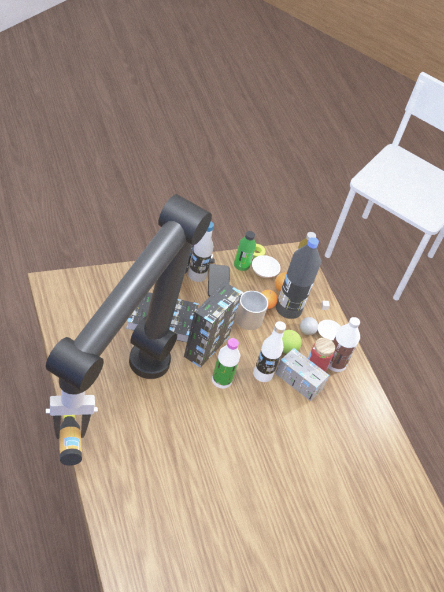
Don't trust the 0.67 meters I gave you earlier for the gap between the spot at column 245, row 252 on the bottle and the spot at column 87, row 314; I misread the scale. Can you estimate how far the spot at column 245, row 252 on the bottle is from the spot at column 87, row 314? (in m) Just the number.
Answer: 0.55
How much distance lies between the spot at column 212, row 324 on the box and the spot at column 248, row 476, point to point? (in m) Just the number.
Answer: 0.43
